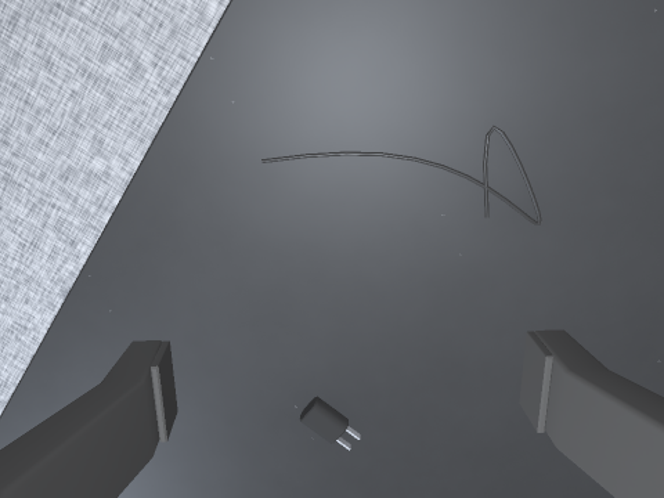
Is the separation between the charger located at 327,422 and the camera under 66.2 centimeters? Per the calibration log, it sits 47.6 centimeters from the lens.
Yes.

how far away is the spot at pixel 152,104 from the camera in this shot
The scene depth at the spot at pixel 152,104 is 133.2 centimeters.

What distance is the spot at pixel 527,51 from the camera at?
Along the camera's viewing axis, the spot at pixel 527,51 is 40.1 centimeters out.

